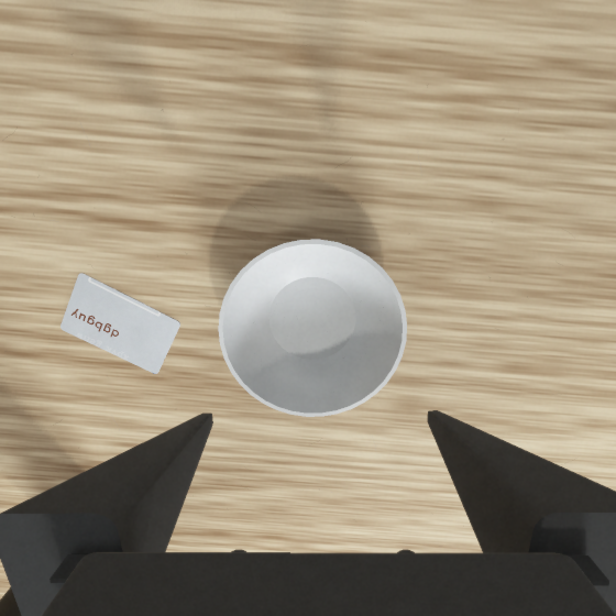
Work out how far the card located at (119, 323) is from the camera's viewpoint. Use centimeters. Approx. 25.3 cm.
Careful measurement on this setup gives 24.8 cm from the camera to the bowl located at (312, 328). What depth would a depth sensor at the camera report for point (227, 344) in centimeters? Approx. 21.8 cm.
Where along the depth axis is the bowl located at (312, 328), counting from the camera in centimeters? 24.8 cm.
